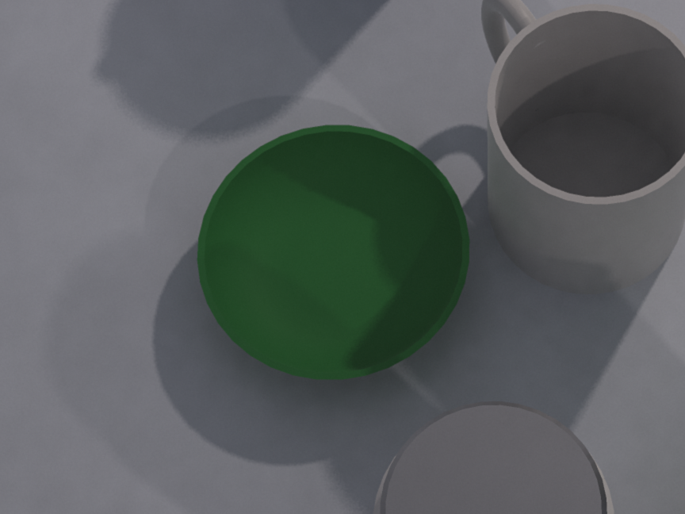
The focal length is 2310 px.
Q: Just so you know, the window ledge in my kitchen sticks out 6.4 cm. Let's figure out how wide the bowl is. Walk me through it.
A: Distance from the camera ≈ 96.0 cm
Edge pixels: (197, 252), (468, 252)
Apparent size = 468 - 197 = 271 px
Actual size = distance from the camera * apparent size / focal length = 96.0 * 271 / 2310 = 11.3 cm
